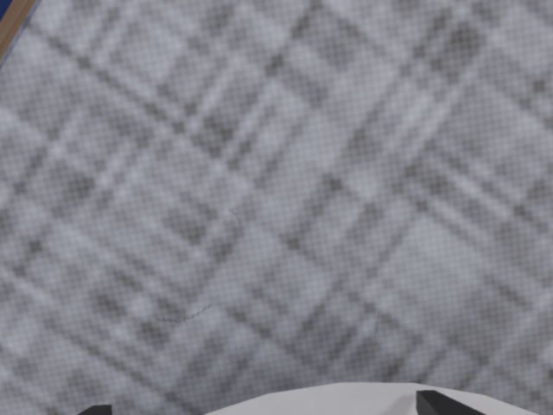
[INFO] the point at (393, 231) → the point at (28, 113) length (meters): 0.095
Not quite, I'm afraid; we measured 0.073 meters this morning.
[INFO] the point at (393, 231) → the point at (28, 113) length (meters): 0.073
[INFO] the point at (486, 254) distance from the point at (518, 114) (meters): 0.028
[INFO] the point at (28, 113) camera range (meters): 0.097
